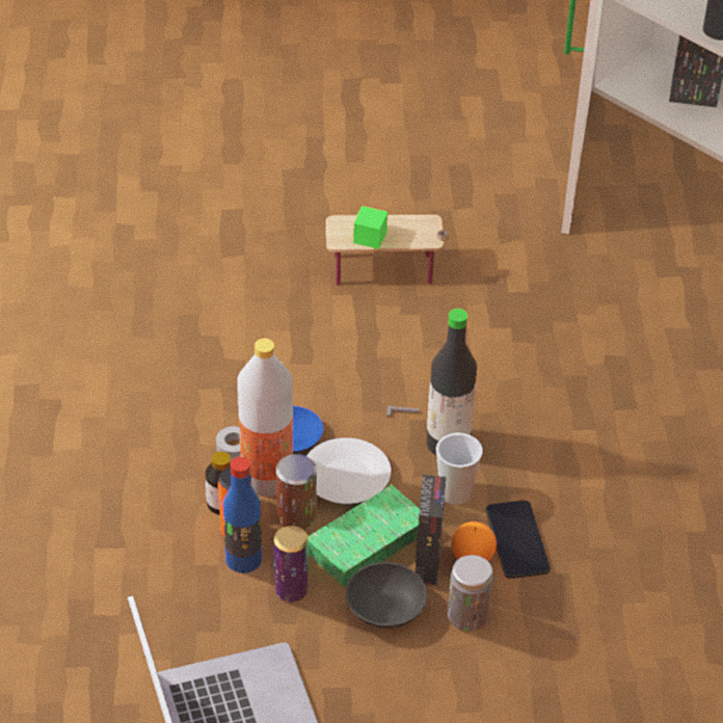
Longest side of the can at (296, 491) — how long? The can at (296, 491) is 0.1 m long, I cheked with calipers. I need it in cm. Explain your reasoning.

True size ≈ 10.0 cm (from the question)
So the length is 10.0 cm.
